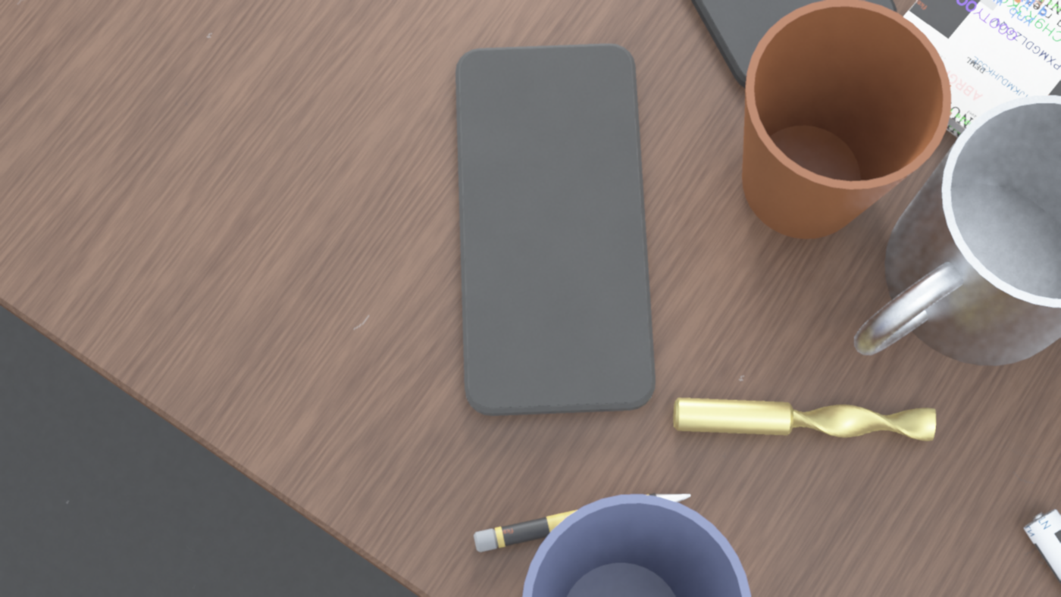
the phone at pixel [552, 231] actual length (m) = 0.157
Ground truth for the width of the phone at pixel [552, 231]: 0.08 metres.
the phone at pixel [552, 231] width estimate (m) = 0.08
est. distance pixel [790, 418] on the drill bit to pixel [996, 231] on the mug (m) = 0.128
